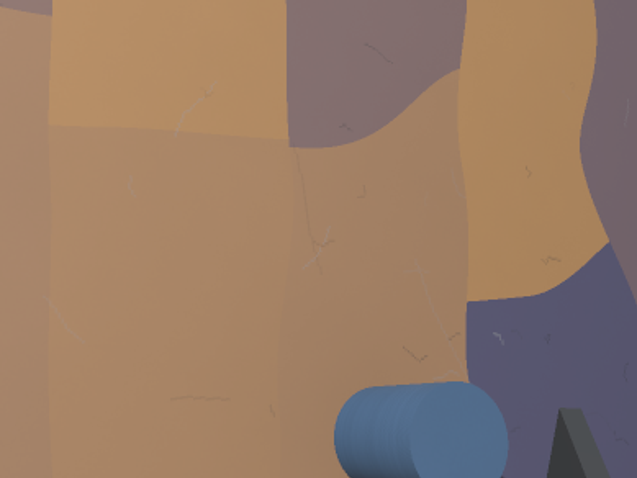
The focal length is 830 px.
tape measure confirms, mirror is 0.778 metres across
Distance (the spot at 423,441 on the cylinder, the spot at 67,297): 0.083 metres
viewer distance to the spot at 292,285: 0.208 metres
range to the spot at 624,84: 0.271 metres
